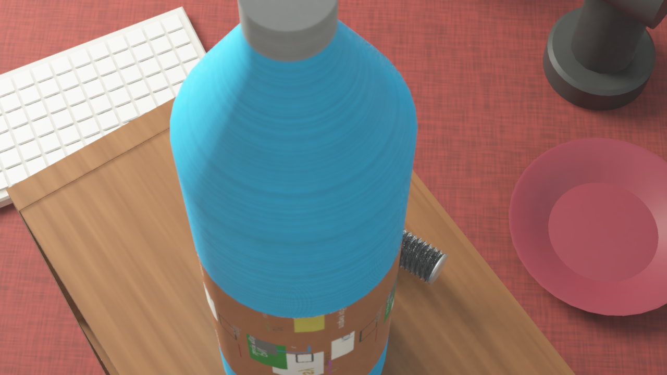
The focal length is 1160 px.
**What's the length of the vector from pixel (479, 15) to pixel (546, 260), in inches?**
11

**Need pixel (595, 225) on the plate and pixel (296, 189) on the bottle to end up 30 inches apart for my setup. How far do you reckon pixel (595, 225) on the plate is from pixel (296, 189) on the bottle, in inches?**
28

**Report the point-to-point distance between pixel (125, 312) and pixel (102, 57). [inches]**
21

